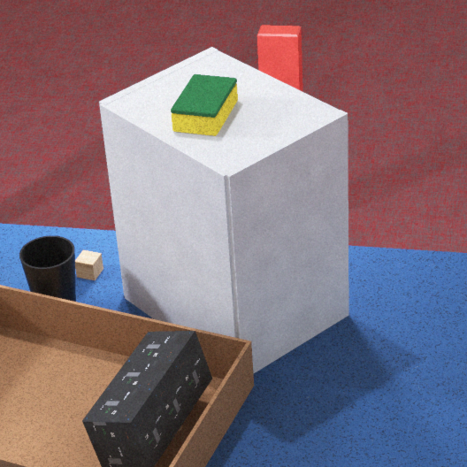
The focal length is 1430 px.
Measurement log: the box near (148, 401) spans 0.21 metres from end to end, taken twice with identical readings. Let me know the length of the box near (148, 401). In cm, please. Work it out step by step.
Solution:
Actual size = 21.0 cm (given)
So the length is 21.0 cm.
